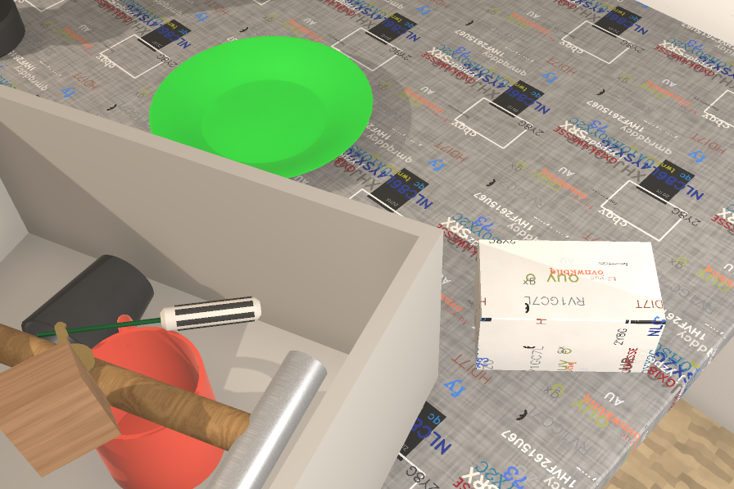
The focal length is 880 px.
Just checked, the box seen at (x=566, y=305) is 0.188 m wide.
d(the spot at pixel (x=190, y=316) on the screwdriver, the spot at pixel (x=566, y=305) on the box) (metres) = 0.368
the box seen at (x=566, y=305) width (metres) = 0.188
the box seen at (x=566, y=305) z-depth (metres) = 0.884
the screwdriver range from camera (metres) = 0.823
